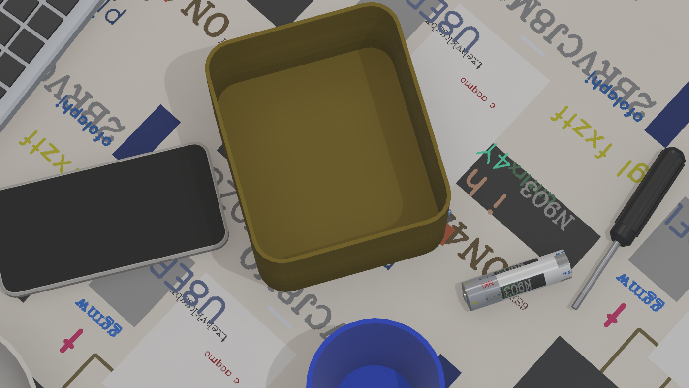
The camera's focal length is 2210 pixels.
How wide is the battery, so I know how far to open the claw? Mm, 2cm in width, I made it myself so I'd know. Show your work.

Real span ≈ 2.0 cm, as given
There's nothing to calculate: the width is 2.0 cm.
